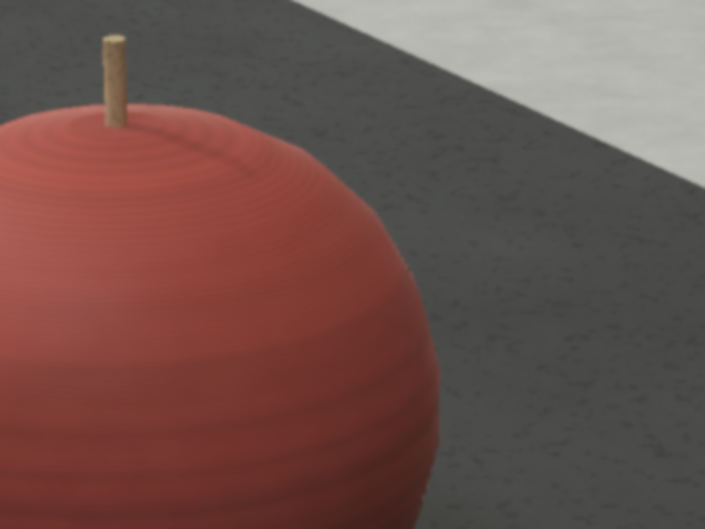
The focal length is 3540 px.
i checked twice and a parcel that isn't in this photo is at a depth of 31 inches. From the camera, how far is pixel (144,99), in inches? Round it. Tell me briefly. I'd say 26 inches.
